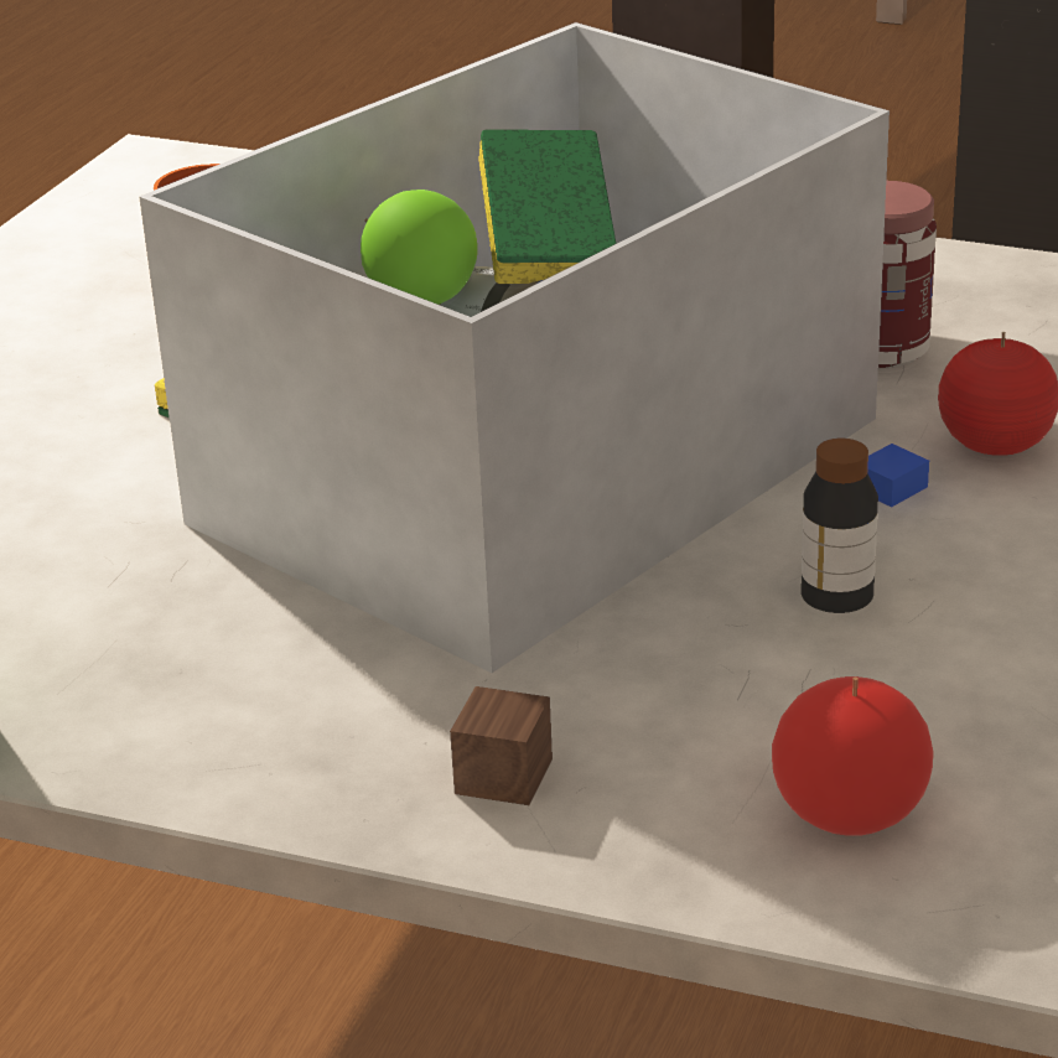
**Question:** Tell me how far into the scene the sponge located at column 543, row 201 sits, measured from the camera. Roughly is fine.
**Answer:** 142 centimeters.

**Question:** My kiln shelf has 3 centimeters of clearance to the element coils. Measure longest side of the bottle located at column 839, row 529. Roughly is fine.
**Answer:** 10 centimeters.

